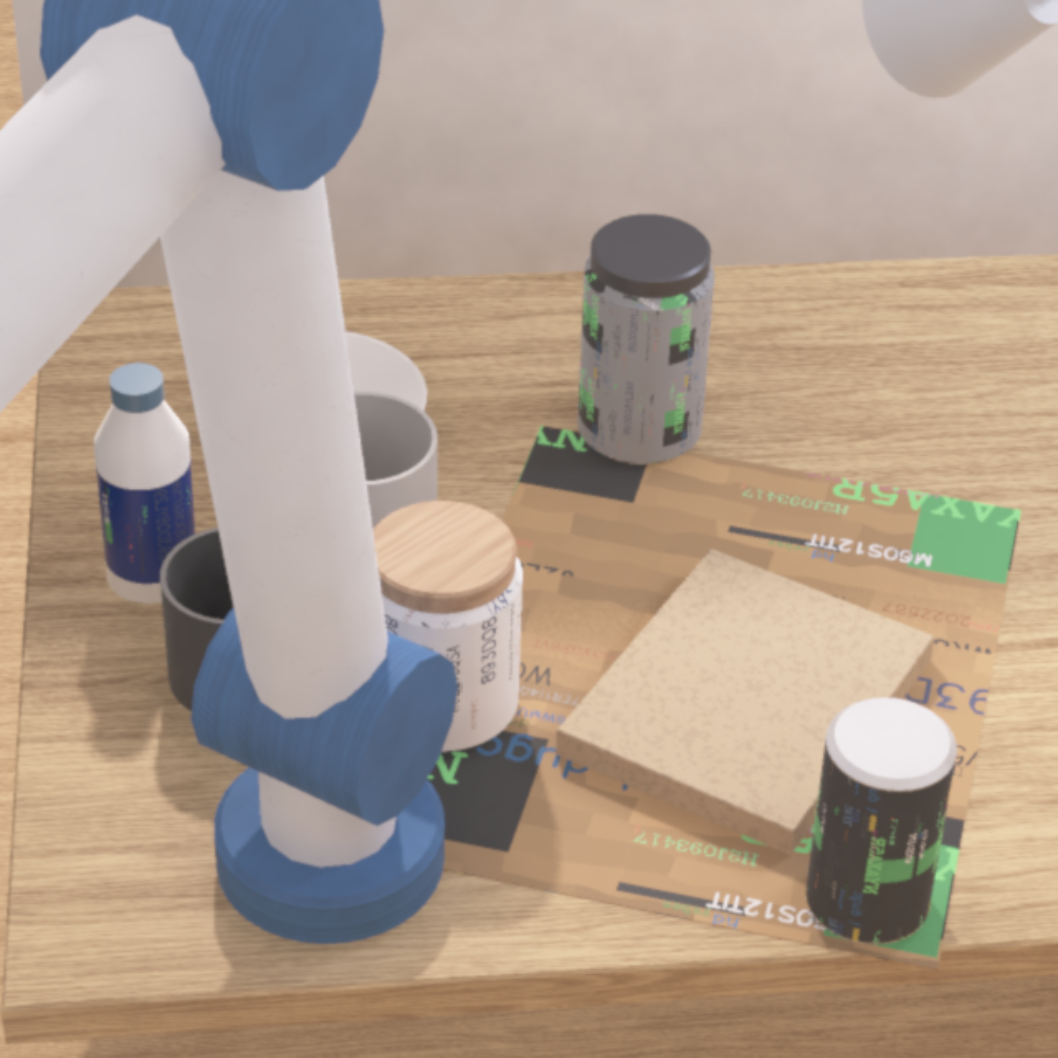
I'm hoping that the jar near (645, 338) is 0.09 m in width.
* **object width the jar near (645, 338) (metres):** 0.08
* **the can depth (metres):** 1.37
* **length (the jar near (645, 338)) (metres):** 0.16
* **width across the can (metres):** 0.06
